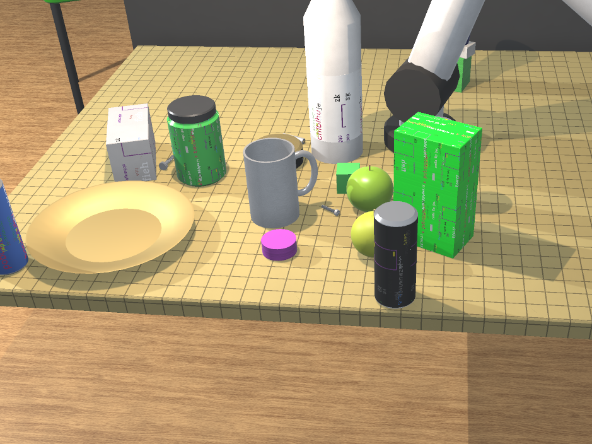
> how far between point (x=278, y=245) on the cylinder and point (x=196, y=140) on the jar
9.6 inches
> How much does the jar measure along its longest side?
5.6 inches
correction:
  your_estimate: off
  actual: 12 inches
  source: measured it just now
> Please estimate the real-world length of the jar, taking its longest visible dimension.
12 inches
